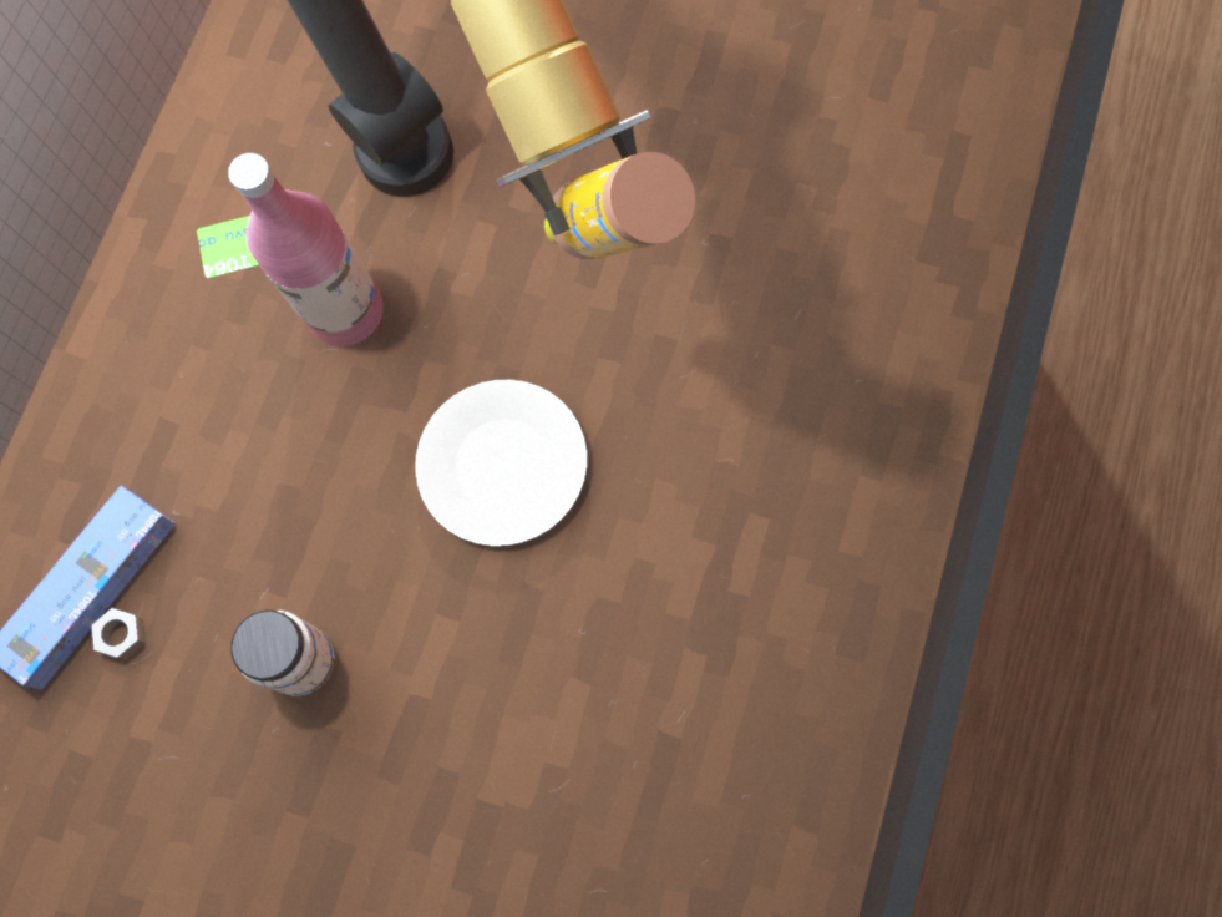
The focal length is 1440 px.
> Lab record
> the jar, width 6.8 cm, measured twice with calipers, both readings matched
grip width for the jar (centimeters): 6.8
